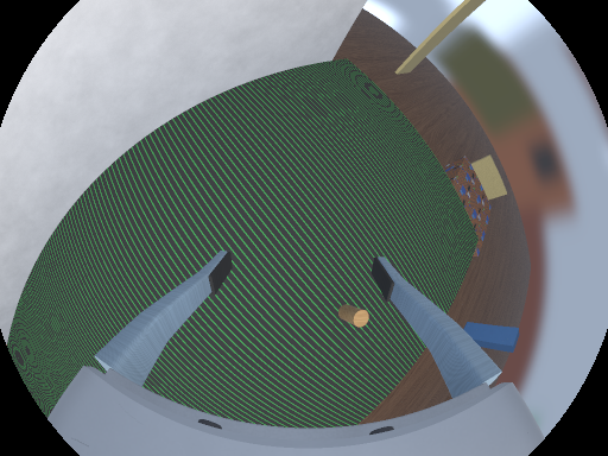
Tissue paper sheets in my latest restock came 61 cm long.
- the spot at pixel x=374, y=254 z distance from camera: 34 cm.
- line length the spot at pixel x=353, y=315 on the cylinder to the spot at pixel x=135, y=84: 50 cm.
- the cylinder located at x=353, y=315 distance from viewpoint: 26 cm.
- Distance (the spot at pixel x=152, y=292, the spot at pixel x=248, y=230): 18 cm.
